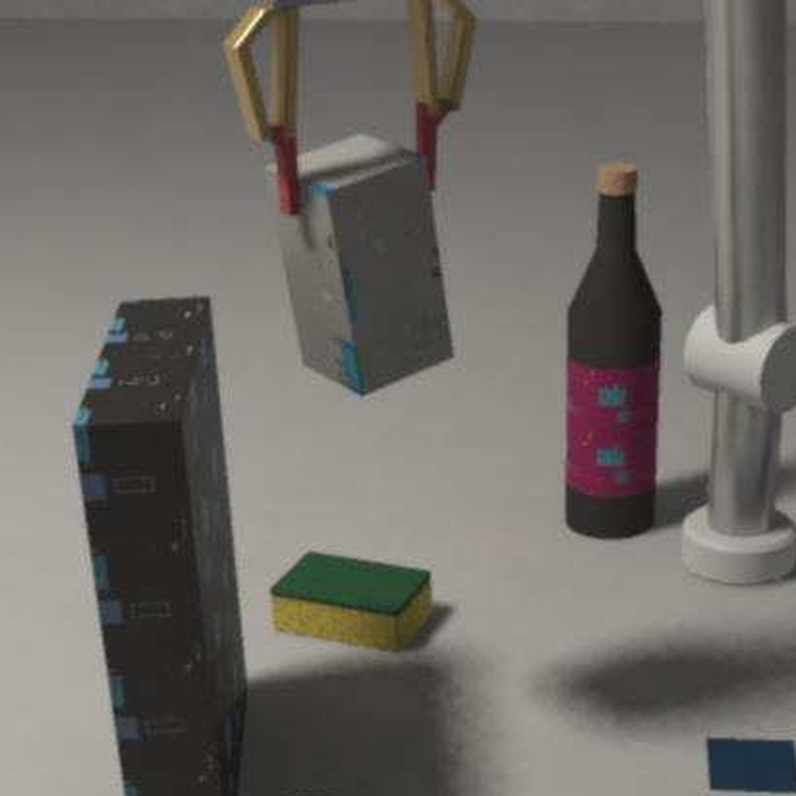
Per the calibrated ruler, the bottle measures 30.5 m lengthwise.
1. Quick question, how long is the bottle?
That 30.5 m doesn't fit this picture. I'd estimate 30.5 cm.
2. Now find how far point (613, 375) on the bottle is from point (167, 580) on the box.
52.6 cm.
